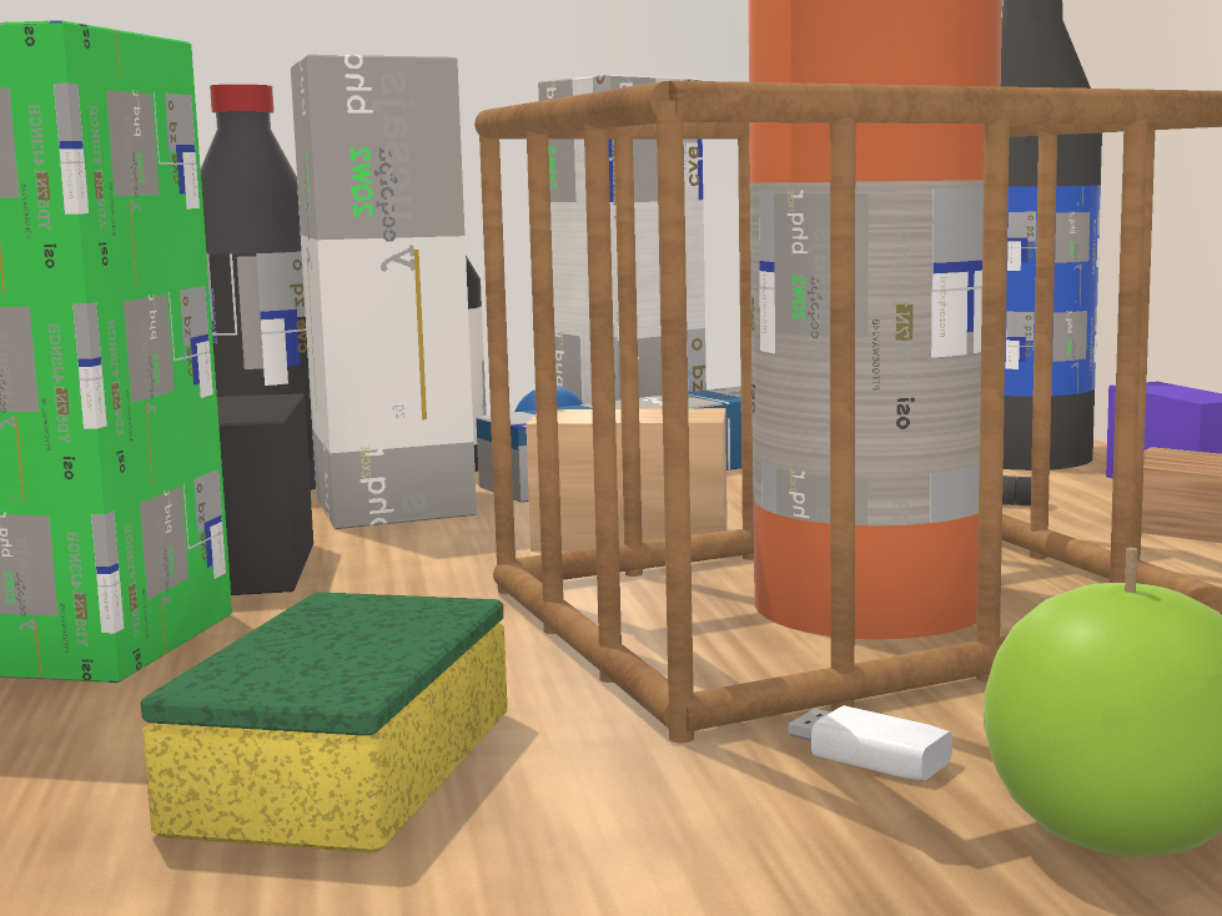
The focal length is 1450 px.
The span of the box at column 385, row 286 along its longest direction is 21.1cm.
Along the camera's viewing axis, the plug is 38.4cm out.
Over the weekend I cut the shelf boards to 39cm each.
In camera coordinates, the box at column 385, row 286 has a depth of 65.5cm.
